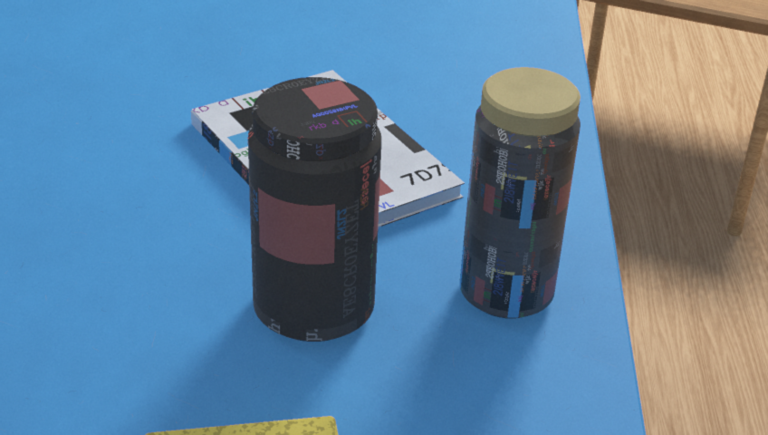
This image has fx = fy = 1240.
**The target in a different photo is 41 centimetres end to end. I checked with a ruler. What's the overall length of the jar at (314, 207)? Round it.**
16 centimetres.

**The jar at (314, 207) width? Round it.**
7 centimetres.

